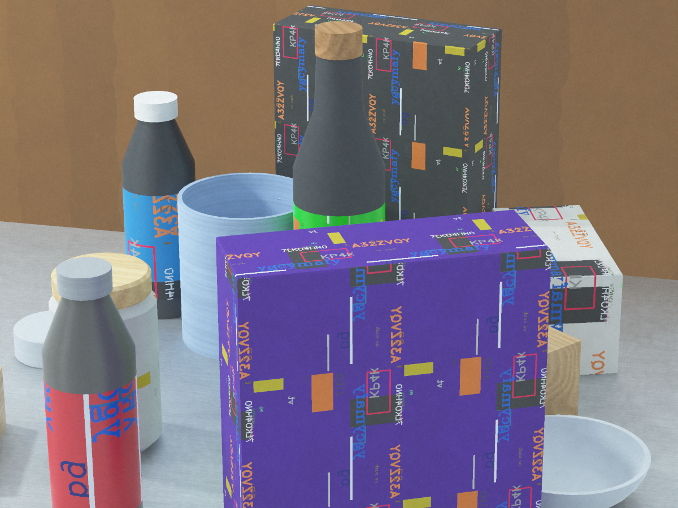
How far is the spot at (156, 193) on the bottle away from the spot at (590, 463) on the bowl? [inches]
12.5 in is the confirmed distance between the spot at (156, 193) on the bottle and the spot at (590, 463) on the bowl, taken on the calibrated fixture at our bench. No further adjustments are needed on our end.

12.5 in

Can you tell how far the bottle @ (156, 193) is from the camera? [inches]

45.2 in

